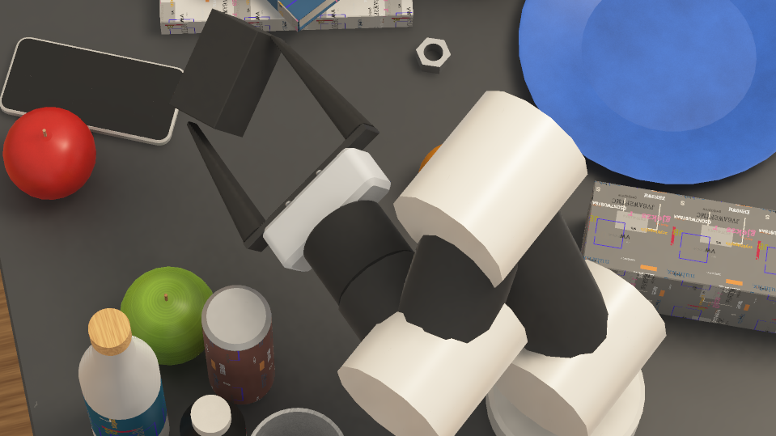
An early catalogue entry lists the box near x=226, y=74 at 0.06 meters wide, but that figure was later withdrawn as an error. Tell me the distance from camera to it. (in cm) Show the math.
Real size ≈ 6.1 cm
Edges: (190, 57), (263, 90)
Size in the image = √((263 − 190)² + (90 − 57)²) = 80 px
Focal length ≈ 2600 px
Distance from the camera = focal length × real size / size in the image = 2600 × 6.1 / 80 = 198.2 cm
